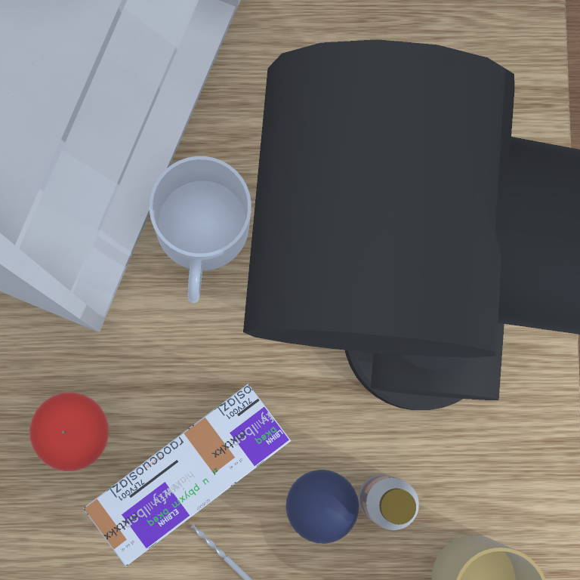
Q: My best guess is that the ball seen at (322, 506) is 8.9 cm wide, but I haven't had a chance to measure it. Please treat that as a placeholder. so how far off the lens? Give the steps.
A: Real size ≈ 6.4 cm
Opposite edges: (286, 506), (358, 506)
Size in pixels = 358 − 286 = 72 px
Focal length ≈ 1220 px
Depth = focal length × real size / size in pixels = 1220 × 6.4 / 72 = 108.4 cm
